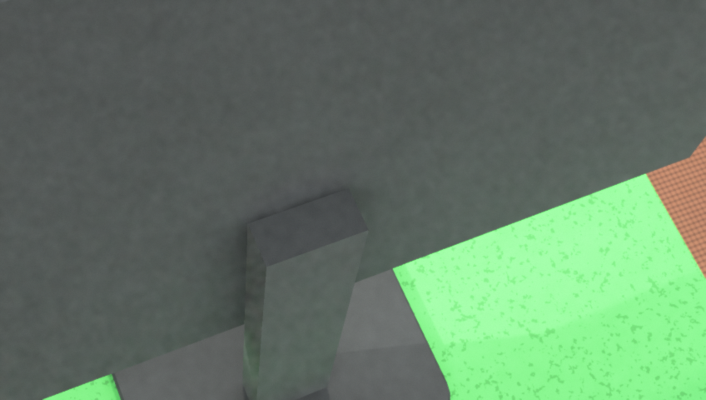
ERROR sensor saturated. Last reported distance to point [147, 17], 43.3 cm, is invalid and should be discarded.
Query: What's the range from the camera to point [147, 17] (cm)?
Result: 38.1
